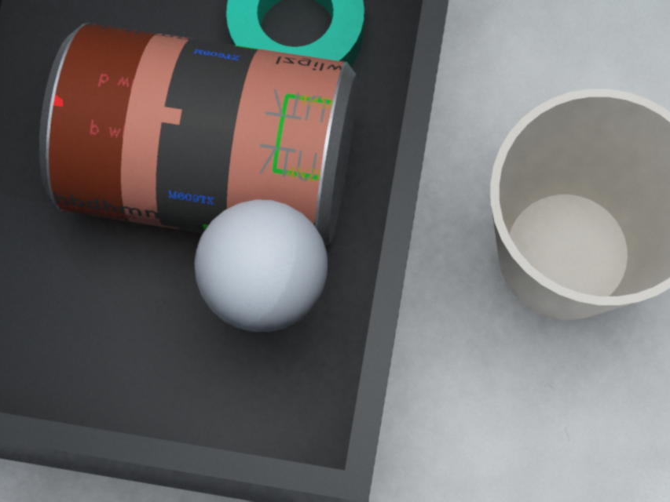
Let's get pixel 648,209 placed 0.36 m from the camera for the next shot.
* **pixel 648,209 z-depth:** 0.488 m
